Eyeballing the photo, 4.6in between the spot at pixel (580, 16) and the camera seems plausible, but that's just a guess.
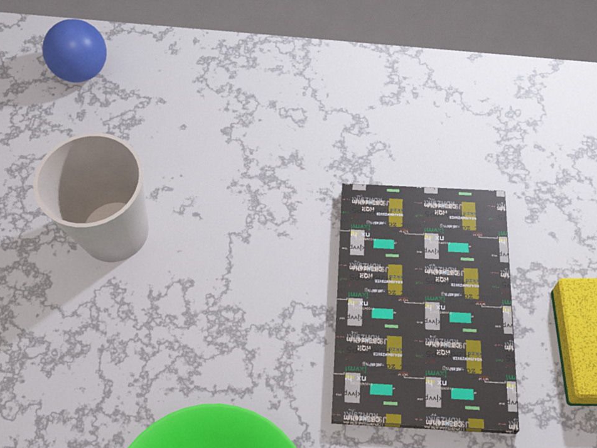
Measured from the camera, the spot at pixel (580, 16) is 71.2in away.
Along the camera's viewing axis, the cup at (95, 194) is 26.7in out.
